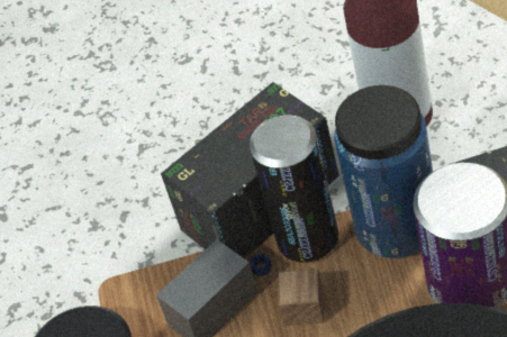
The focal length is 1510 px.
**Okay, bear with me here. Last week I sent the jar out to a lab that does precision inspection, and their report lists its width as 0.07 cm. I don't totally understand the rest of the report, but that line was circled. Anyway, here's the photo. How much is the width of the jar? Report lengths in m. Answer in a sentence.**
0.07 cm can't be right. It looks like about 0.07 metres.

